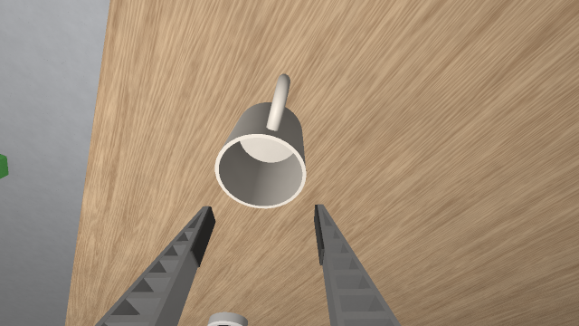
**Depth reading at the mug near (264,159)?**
About 249mm.

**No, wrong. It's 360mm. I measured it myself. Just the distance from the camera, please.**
360mm.

